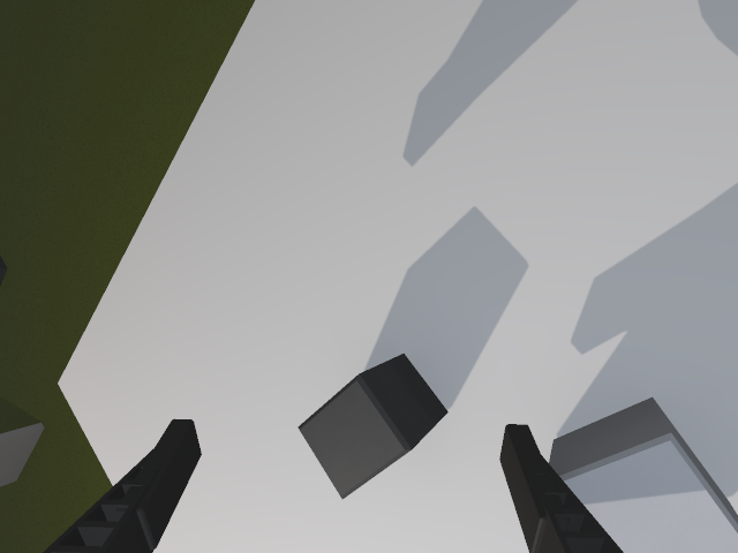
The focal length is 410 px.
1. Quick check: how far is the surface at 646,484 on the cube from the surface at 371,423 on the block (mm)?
83 mm.
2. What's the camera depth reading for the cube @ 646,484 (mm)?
115 mm.
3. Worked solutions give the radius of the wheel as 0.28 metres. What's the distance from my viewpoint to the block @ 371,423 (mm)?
147 mm.
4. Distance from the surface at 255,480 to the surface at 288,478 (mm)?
25 mm.
